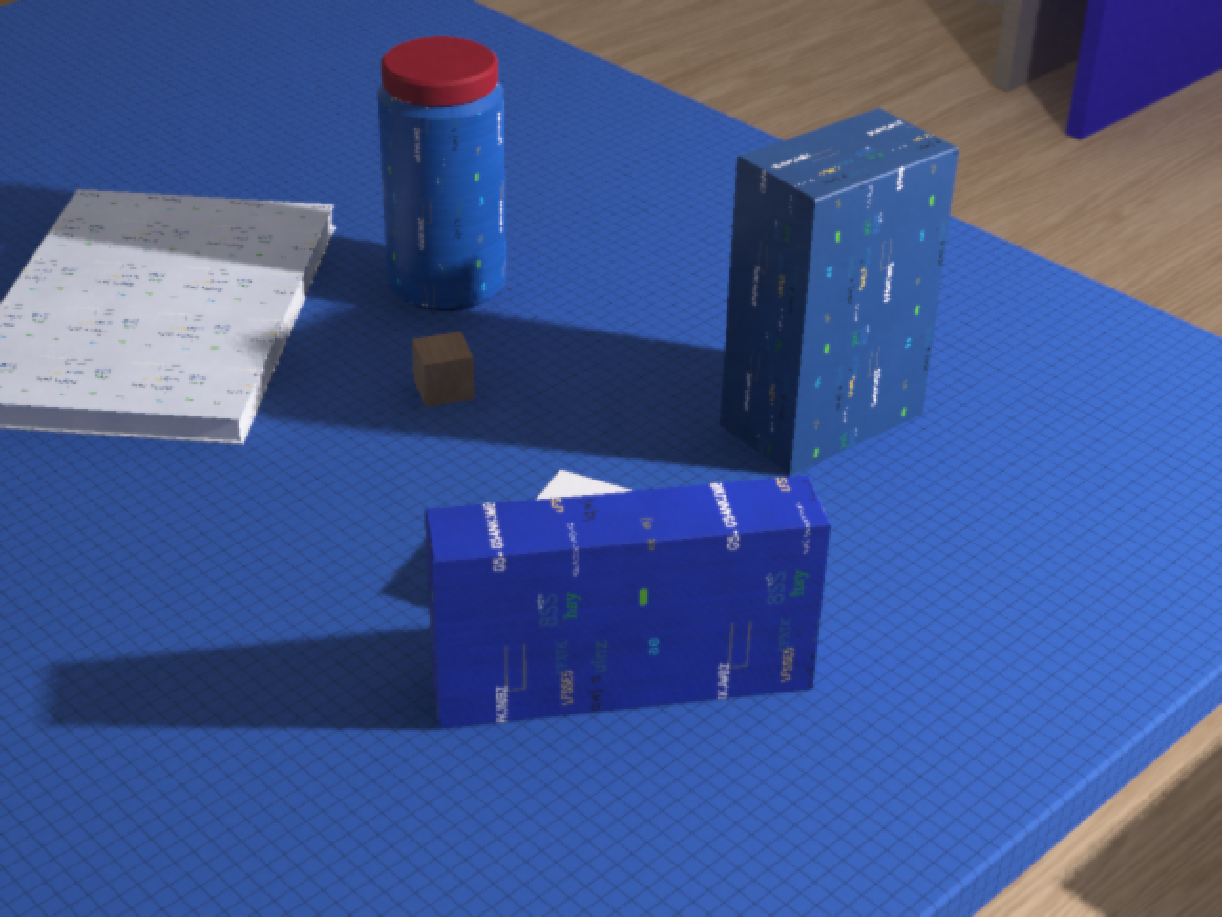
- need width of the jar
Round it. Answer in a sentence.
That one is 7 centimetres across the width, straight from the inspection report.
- The span of the jar from edge to edge is 7 centimetres.
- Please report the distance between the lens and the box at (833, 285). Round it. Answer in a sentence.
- The camera is separated from the box at (833, 285) by 98 centimetres.
